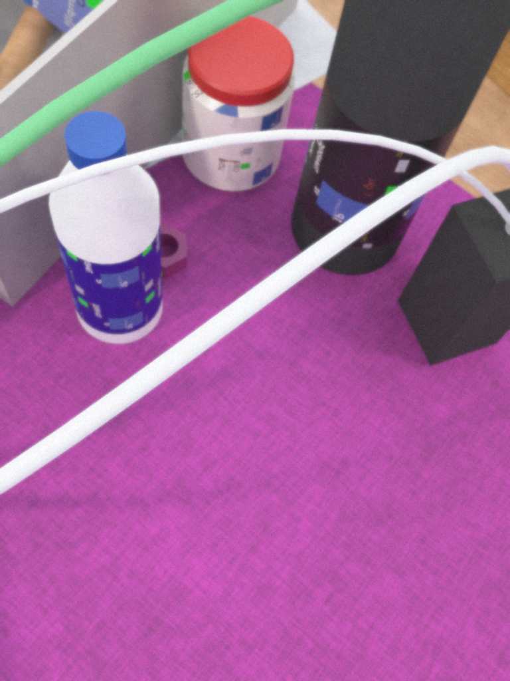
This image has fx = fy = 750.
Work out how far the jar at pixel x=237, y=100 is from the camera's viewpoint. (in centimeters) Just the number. 49.9
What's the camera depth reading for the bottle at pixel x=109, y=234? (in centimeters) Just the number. 40.8
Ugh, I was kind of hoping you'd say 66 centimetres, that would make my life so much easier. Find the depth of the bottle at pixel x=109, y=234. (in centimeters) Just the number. 40.8
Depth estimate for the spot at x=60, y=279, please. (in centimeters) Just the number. 54.5
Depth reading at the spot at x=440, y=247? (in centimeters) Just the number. 47.9
